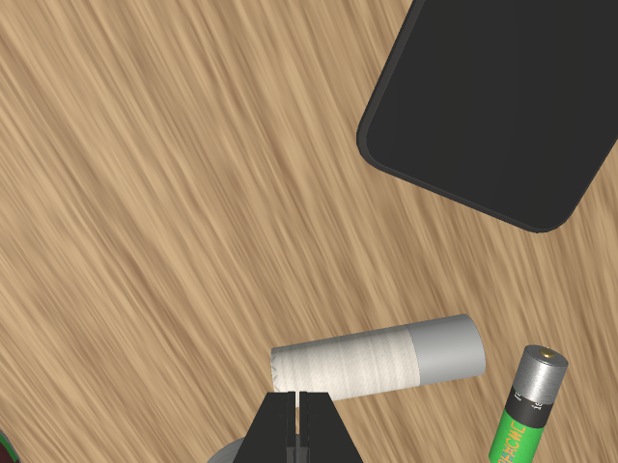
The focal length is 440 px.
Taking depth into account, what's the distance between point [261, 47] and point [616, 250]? Roughly 141mm.
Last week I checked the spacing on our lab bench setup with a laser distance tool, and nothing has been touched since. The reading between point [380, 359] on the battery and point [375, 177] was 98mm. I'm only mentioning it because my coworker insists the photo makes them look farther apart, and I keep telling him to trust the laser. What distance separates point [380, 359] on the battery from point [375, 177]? I get 98mm.
